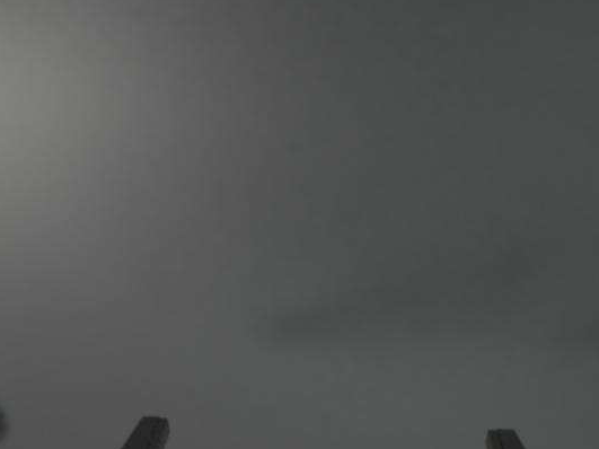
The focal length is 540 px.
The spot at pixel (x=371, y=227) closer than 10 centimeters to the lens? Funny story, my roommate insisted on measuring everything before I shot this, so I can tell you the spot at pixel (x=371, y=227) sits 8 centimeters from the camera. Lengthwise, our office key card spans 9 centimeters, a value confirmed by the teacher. yes
